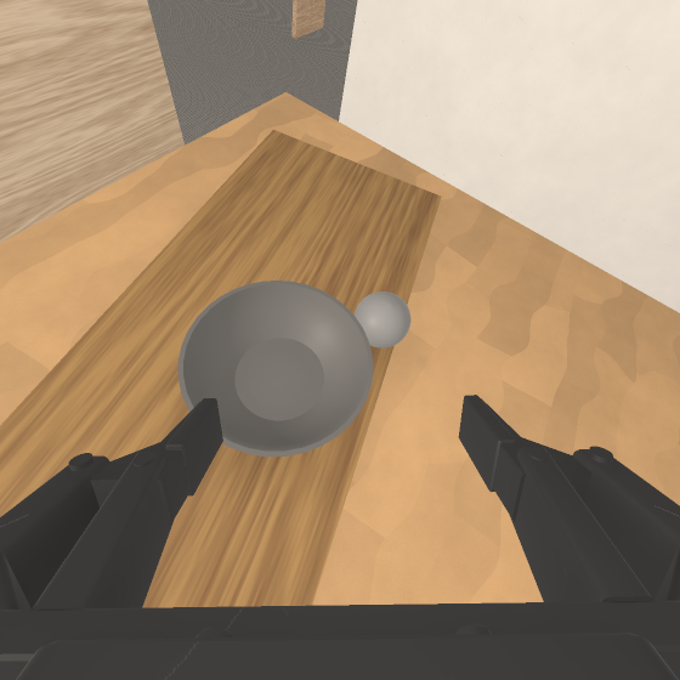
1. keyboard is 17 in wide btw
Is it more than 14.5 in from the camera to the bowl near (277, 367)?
no
